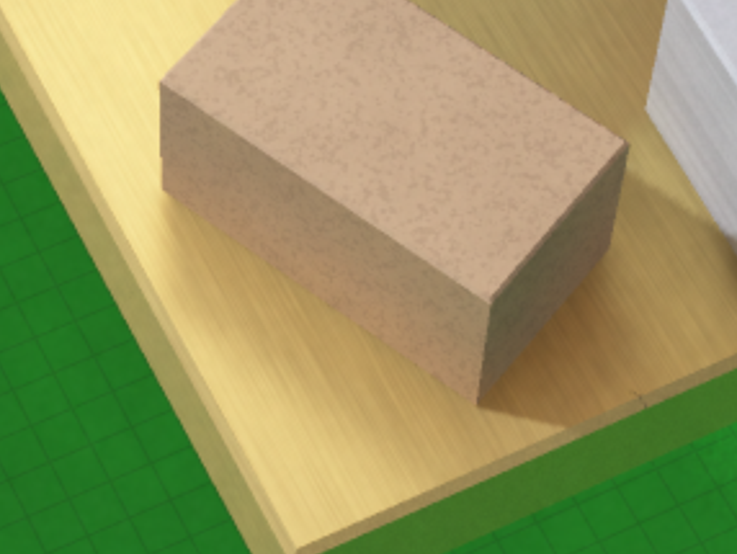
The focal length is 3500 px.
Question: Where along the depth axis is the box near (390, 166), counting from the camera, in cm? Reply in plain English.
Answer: The scene depth at the box near (390, 166) is 65 centimetres.

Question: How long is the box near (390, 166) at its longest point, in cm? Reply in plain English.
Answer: The overall length of the box near (390, 166) works out to 8.6 centimetres.

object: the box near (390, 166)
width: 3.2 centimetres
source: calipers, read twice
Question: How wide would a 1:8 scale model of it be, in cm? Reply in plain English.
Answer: Going by the figure you gave, it's 0.4 centimetres.

